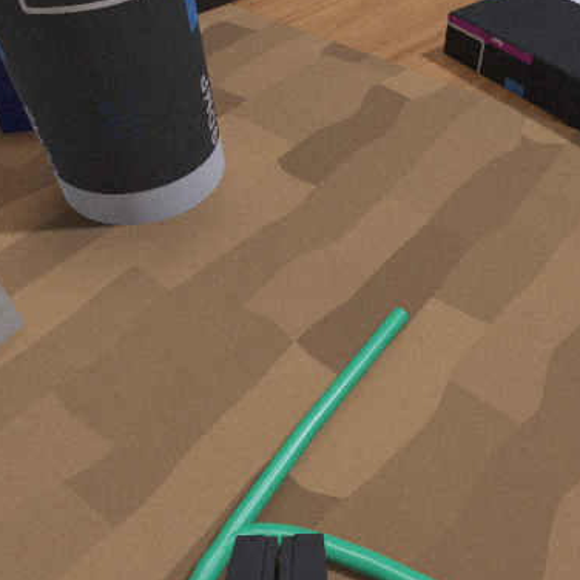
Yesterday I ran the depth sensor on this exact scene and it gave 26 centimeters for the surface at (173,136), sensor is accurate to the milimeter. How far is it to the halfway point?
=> 13 centimeters
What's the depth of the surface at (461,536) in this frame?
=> 17.6 centimeters
